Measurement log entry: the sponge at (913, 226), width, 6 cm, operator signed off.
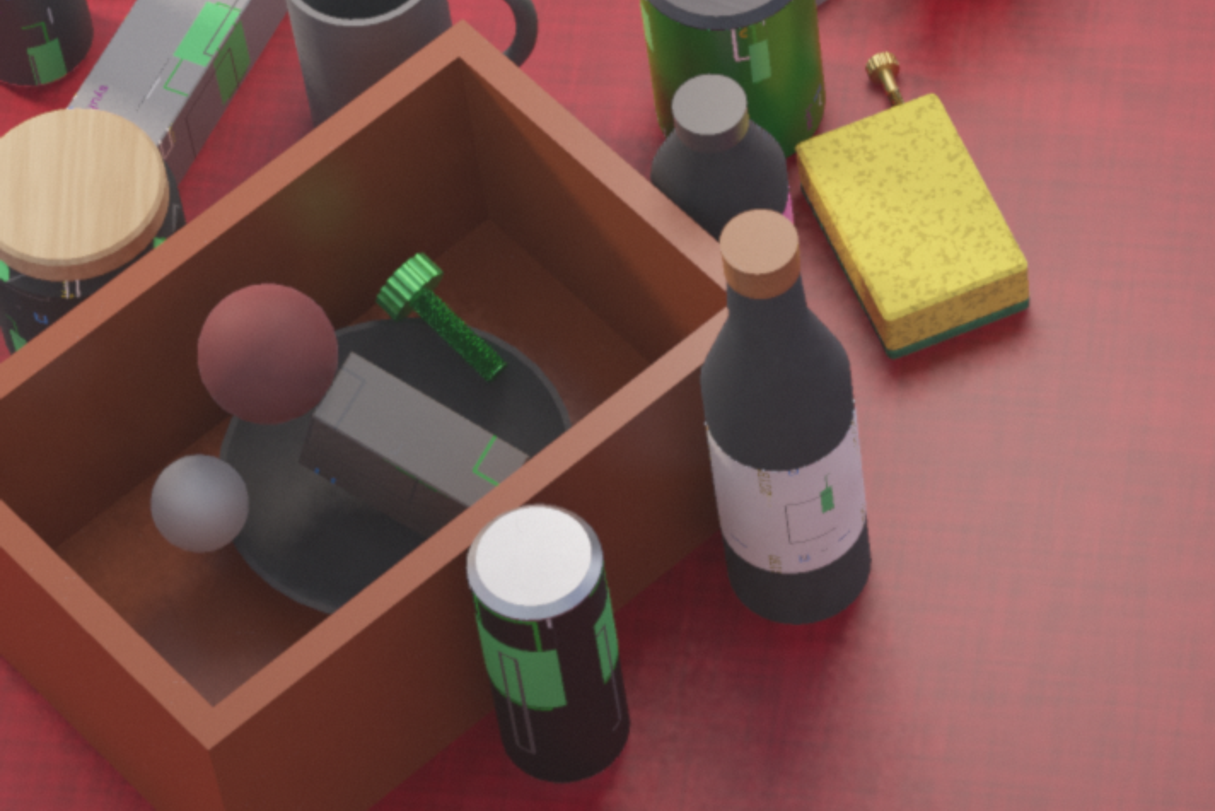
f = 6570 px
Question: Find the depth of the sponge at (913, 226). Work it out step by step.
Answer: Actual span ~ 6.0 cm, as given
Edge pixels: (840, 263), (984, 188)
Span in pixels = sqrt((984 - 840)**2 + (263 - 188)**2) = 162 px
Depth = focal length * actual span / span in pixels = 6570 * 6.0 / 162 = 243.3 cm
